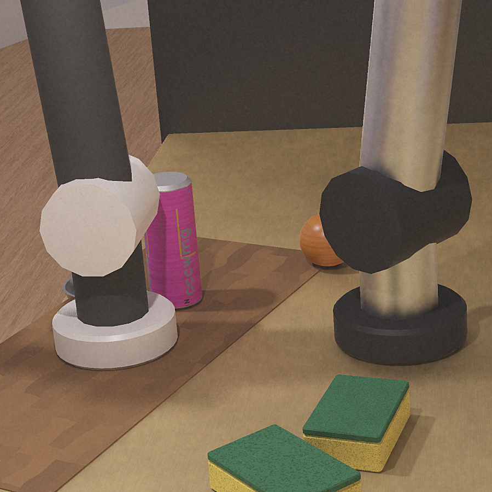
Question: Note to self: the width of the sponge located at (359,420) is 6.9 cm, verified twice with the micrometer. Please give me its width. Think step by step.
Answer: True size ≈ 6.9 cm (as stated)
So the width is 6.9 cm.
